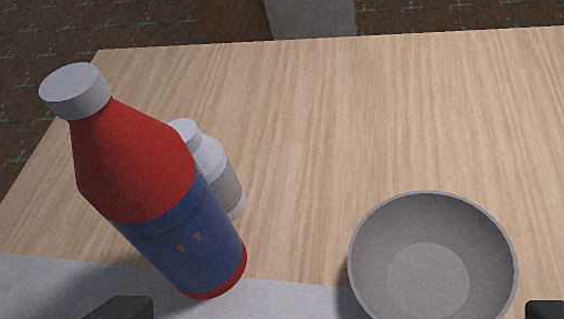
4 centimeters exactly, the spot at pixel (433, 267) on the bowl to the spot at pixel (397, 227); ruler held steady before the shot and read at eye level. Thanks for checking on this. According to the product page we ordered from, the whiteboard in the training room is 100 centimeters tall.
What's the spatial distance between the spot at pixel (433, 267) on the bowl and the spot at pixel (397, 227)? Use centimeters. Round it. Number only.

4

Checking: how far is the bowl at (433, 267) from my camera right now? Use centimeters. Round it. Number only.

31

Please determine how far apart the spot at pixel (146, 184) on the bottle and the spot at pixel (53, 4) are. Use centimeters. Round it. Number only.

241

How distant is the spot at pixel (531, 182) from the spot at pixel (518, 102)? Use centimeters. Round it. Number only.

10

